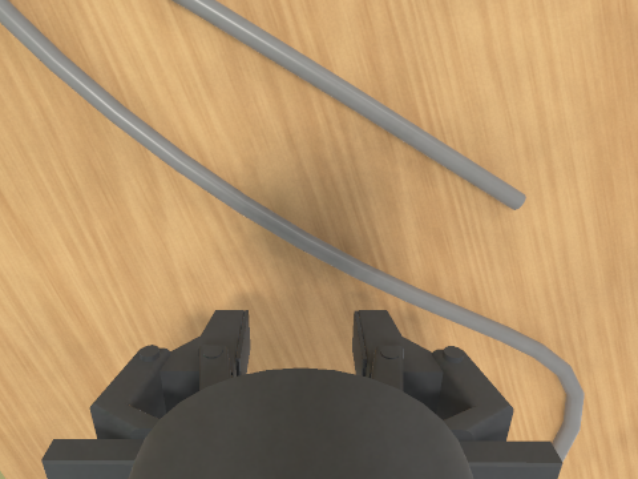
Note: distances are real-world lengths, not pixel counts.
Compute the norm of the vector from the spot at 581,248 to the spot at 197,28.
about 15.4 centimeters

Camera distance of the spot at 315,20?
about 15 centimeters

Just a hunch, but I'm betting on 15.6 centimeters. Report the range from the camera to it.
about 15 centimeters

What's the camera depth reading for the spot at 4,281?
about 16.6 centimeters

